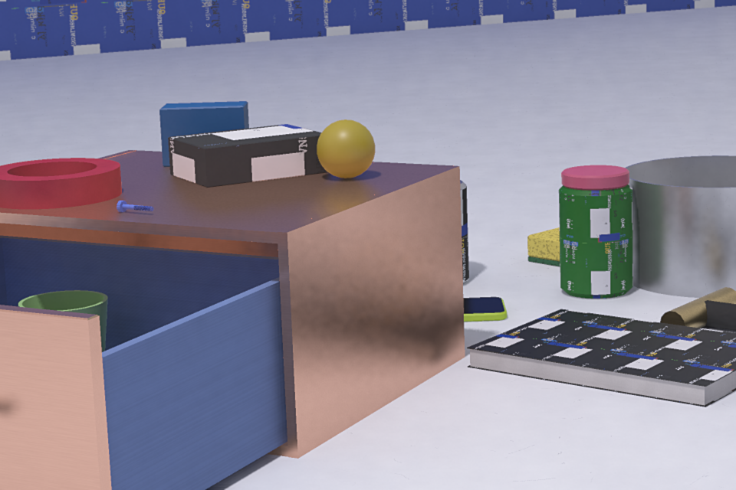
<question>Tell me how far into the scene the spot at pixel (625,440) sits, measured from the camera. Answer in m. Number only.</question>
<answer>1.39</answer>
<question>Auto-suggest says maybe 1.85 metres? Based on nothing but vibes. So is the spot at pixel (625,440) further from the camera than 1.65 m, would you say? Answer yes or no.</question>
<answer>No</answer>
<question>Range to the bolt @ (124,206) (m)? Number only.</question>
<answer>1.44</answer>
